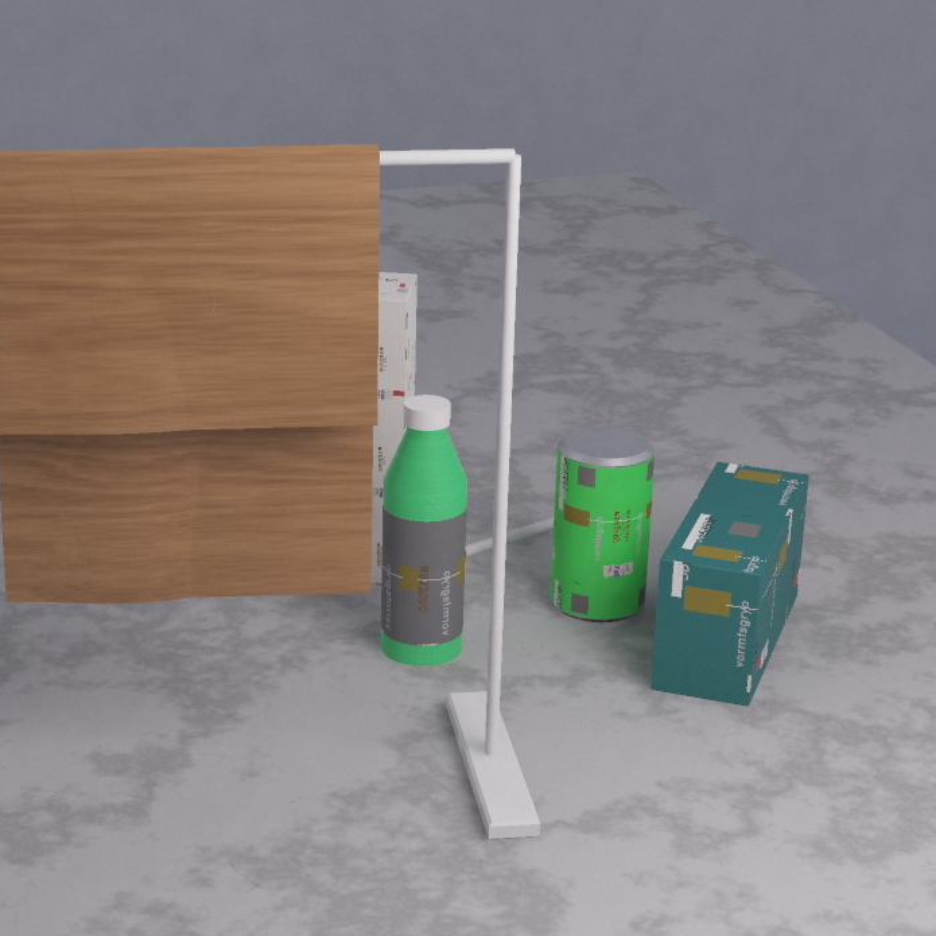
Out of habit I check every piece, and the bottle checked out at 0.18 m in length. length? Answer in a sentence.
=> It's 0.18 m long.
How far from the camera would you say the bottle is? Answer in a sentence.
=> It's 1.48 m away.
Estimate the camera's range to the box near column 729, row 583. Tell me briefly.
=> Depth: 1.44 m.
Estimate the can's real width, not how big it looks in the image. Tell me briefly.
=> 0.06 m
